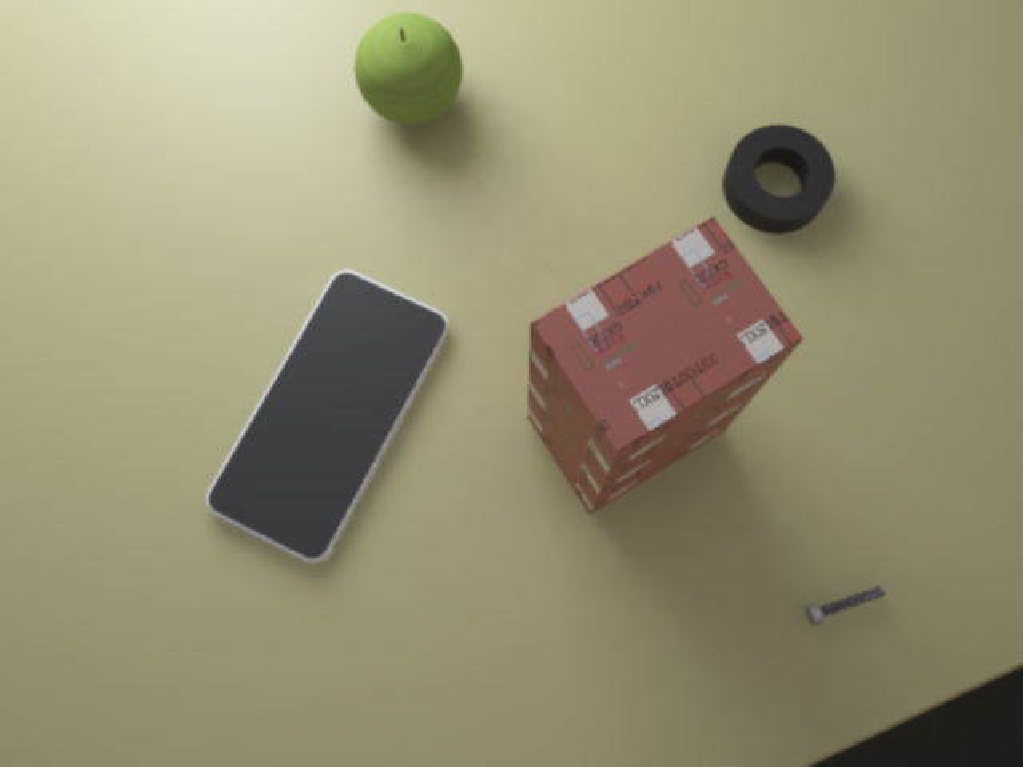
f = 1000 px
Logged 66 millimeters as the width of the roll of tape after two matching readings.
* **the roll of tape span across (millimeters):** 66
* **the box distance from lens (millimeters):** 441
